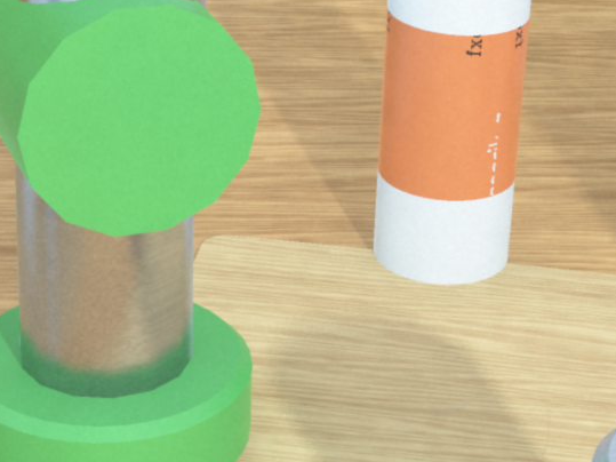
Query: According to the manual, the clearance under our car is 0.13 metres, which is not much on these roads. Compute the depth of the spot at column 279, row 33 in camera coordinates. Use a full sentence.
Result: The spot at column 279, row 33 sits 1.087 metres from the camera.
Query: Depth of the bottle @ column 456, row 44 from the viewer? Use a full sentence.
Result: The z-distance from the camera to the bottle @ column 456, row 44 is 0.775 metres.
